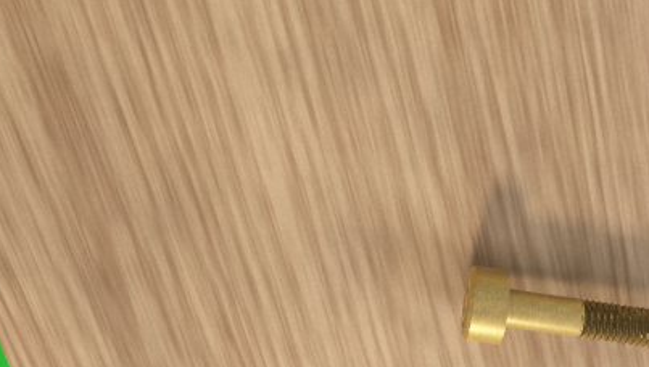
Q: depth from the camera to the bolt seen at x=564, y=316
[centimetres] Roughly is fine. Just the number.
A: 16
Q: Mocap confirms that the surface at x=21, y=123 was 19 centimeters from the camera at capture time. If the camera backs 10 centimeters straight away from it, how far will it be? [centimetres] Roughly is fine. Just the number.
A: 29
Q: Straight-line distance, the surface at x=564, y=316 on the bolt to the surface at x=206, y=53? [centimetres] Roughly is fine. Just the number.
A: 11
